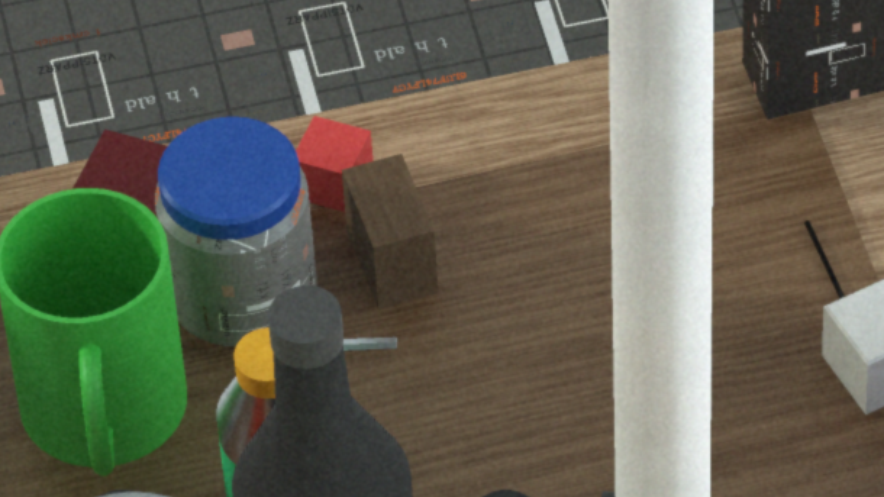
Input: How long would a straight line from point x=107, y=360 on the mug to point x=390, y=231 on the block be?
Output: 0.5 feet
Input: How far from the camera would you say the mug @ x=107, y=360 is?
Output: 7.7 feet
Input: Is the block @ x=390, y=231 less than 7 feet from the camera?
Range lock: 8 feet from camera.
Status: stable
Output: no
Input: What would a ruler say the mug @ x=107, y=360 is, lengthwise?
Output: 0.4 feet
